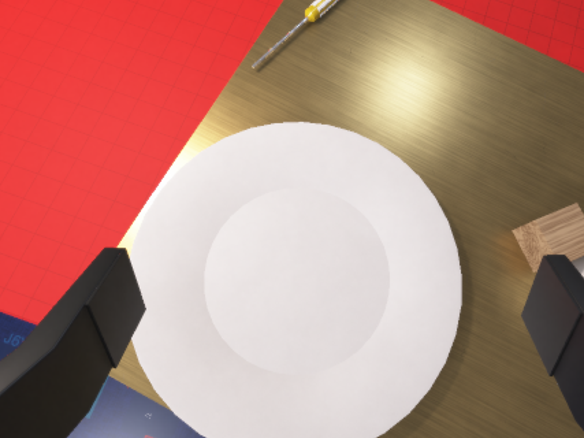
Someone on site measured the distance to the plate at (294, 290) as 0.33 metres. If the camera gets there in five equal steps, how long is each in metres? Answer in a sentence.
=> It works out to 0.066 metres.
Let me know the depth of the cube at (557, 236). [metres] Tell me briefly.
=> Depth: 0.3 metres.
